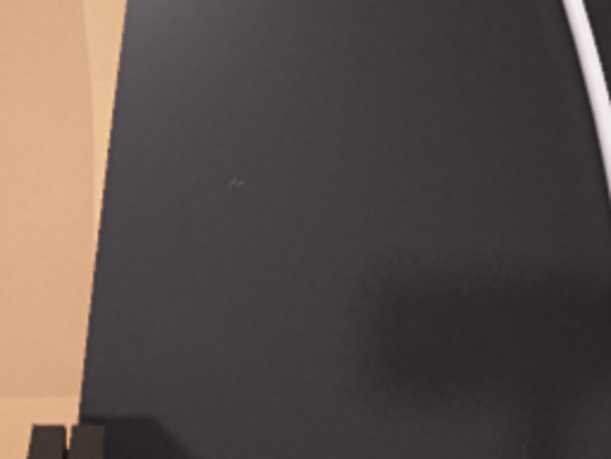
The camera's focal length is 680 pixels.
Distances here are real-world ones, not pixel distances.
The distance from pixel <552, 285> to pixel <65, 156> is 11.6 cm.
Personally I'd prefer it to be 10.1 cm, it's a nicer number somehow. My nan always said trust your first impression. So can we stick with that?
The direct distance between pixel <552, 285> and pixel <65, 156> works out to 11.6 cm.
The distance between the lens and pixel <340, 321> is 13.8 cm.
